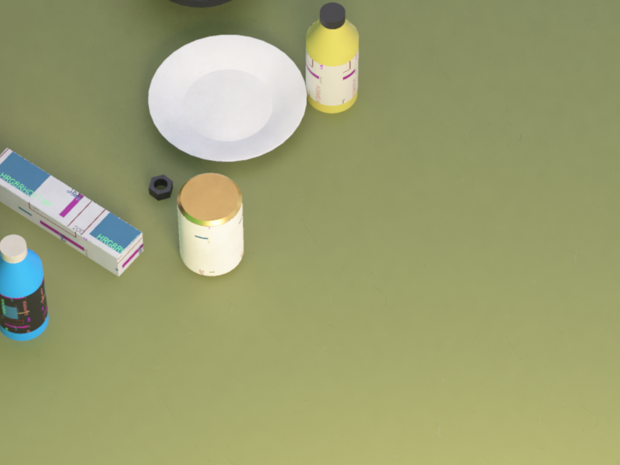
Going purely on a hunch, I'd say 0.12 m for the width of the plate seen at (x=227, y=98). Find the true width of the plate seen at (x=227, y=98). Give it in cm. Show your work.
Distance from the camera ≈ 388.4 cm
Edges: (148, 98), (306, 98)
Span in the image = 306 − 148 = 158 px
Focal length ≈ 3250 px
Physical span = distance from the camera × span in the image ÷ focal length = 388.4 × 158 ÷ 3250 = 18.9 cm
